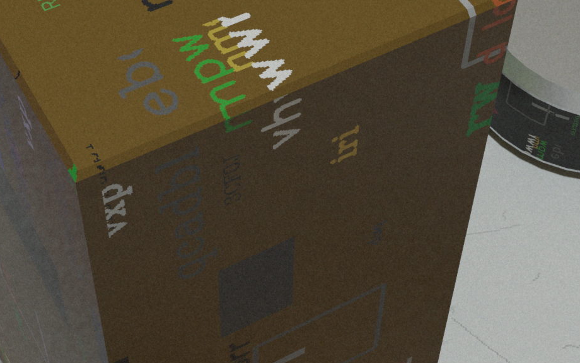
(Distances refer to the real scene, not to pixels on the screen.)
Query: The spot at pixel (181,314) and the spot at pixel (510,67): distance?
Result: 23.4 cm
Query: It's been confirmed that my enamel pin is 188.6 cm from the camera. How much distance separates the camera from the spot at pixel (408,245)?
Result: 19.7 cm
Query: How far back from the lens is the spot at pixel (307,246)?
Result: 18.1 cm
